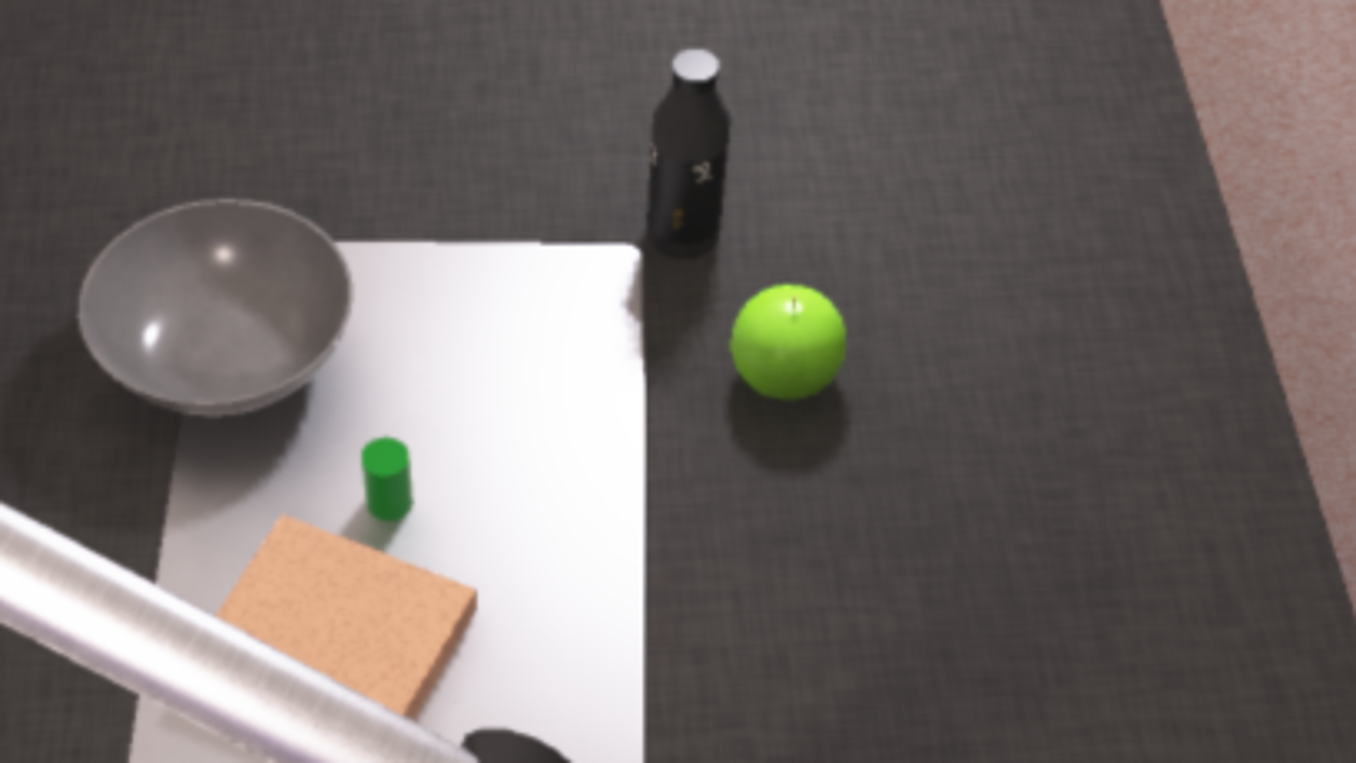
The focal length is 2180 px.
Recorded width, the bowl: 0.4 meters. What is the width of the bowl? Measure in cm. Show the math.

Actual size = 40.0 cm (given)
Answer: 40.0 cm
